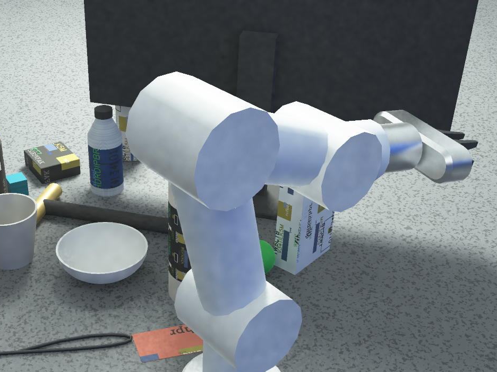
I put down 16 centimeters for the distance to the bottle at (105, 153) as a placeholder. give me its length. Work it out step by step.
Depth ≈ 122.6 cm
Opposite edges: (103, 105), (107, 196)
Size in the image = sqrt((107 - 103)^2 + (196 - 105)^2) = 91 px
Focal length ≈ 740 px
Physical size = depth * size in the image / focal length = 122.6 * 91 / 740 = 15.1 cm
